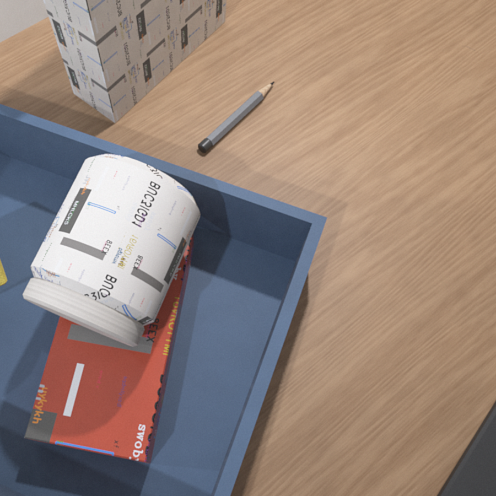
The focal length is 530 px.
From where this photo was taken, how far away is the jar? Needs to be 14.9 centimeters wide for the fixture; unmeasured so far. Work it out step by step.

True size ≈ 8.3 cm
Edge pixels: (55, 218), (175, 272)
Size in pixels = √((175 - 55)² + (272 - 218)²) = 132 px
Depth = focal length × true size / size in pixels = 530 × 8.3 / 132 = 33.3 cm
